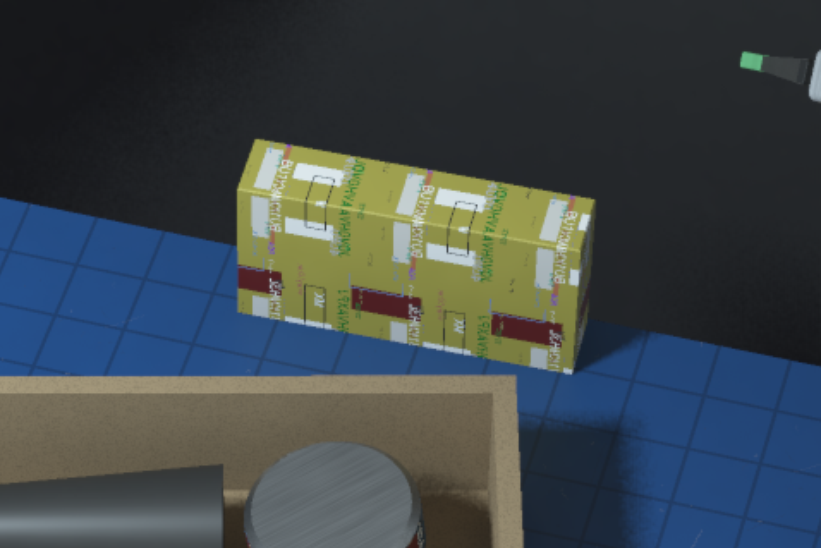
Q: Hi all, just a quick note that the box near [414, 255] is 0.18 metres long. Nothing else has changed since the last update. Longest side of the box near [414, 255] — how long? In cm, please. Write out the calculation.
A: Physical size ≈ 18.0 cm (your figure)
No estimate is needed, so the answer is 18.0 cm.
